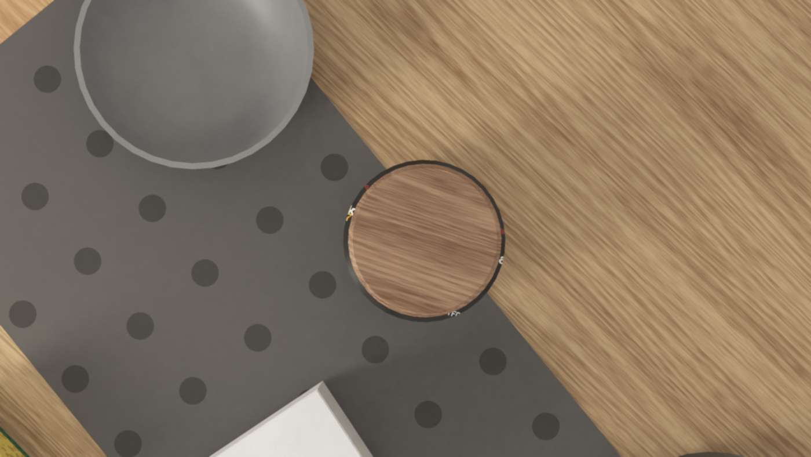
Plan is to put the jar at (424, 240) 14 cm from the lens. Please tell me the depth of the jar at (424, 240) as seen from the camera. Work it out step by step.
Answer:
Real size ≈ 7.0 cm
Edges: (367, 297), (481, 183)
Size in the image = sqrt((481 - 367)^2 + (297 - 183)^2) = 161 px
Focal length ≈ 1530 px
Depth = focal length * real size / size in the image = 1530 * 7.0 / 161 = 66.5 cm
